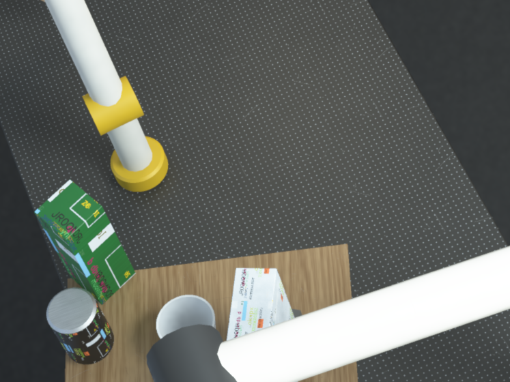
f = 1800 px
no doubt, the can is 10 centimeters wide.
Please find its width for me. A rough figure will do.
10 centimeters
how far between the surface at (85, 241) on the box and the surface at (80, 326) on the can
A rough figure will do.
about 17 centimeters
